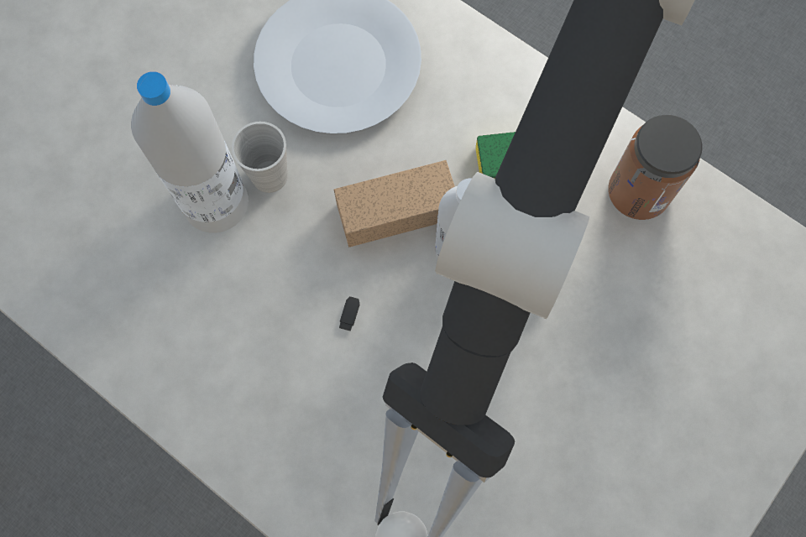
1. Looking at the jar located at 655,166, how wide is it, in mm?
Maybe 81 millimeters.
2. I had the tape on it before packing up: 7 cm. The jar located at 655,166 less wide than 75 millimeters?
Yes
